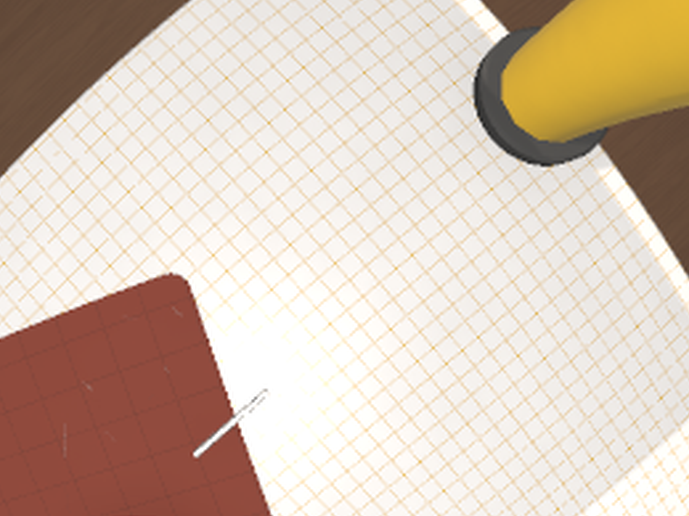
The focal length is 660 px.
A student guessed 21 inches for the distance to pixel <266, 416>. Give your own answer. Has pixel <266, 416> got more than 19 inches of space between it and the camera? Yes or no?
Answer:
no
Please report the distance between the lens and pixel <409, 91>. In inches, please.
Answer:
approx. 16 inches
